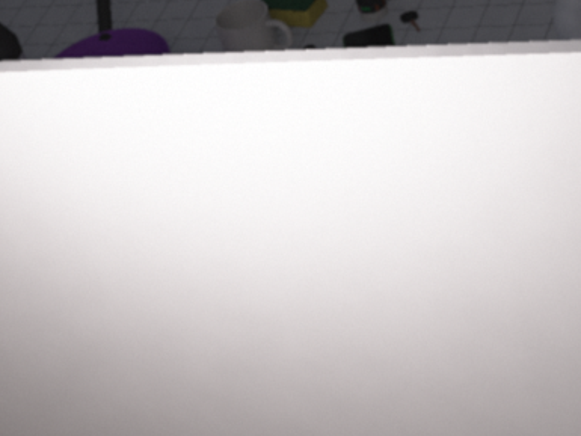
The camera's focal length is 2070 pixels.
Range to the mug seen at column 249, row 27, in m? 3.03
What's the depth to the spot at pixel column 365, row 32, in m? 3.06
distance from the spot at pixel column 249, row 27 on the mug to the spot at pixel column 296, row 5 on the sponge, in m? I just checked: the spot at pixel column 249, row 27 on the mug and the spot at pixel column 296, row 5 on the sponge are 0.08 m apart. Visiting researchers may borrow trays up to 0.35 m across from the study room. 0.08
